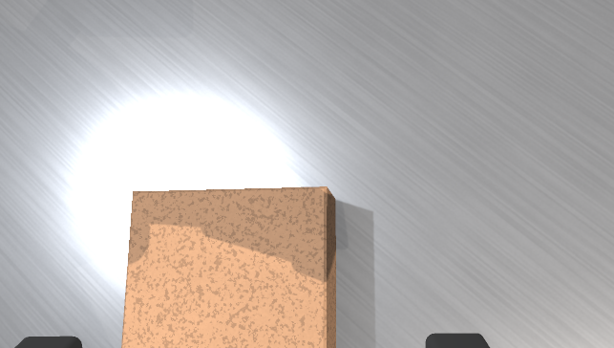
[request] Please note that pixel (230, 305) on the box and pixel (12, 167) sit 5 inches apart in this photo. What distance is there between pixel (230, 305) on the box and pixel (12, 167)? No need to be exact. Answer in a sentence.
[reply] The segment joining pixel (230, 305) on the box and pixel (12, 167) has a length of 5 inches.
